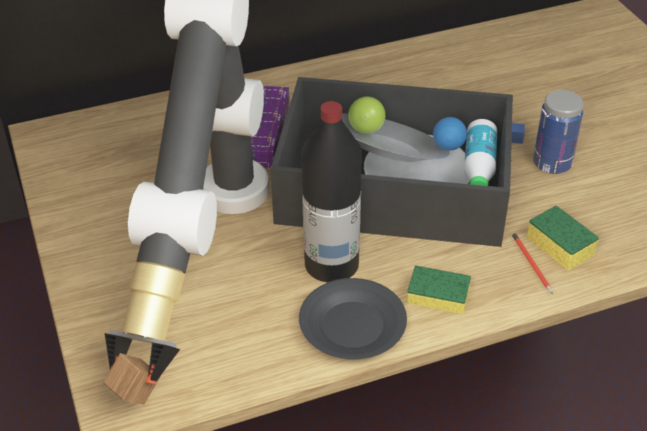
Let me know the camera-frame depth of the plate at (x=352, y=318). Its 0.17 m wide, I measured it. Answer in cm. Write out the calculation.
Physical size ≈ 17.0 cm (from the question)
Edges: (298, 318), (406, 318)
Size in the image = 406 − 298 = 108 px
Focal length ≈ 1010 px
Depth = focal length × physical size / size in the image = 1010 × 17.0 / 108 = 159.0 cm
